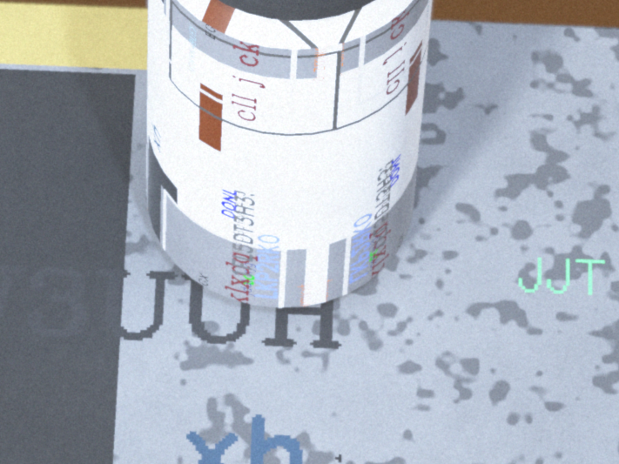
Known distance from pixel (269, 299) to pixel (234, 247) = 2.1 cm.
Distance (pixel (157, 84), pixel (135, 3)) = 93 cm
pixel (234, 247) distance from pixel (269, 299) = 2.1 cm
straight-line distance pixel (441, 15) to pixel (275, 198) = 93.2 cm
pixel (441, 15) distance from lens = 205.2 cm
